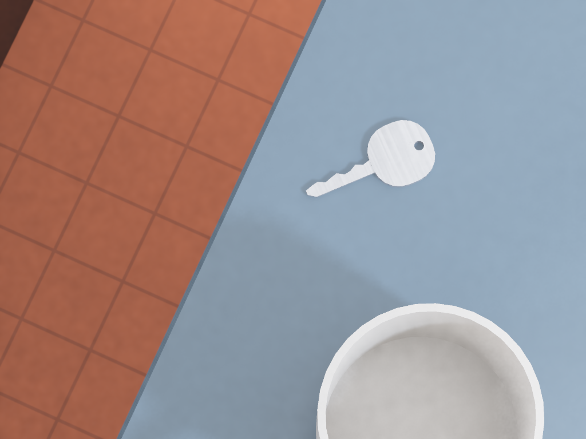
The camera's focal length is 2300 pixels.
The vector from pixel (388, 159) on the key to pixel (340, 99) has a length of 3.2 cm.
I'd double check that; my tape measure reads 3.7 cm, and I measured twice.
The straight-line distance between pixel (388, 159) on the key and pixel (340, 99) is 3.7 cm.
